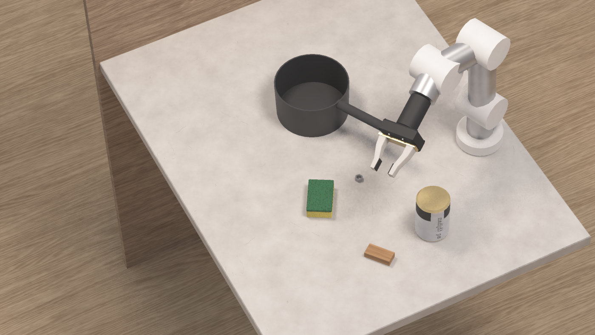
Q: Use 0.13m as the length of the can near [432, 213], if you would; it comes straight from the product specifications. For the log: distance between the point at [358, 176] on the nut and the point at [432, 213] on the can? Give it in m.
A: 0.27m
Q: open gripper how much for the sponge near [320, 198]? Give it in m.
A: 0.06m wide.
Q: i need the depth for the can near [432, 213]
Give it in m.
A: That's 4.72m.
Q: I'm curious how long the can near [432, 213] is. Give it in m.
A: Using the given value, 0.13m.
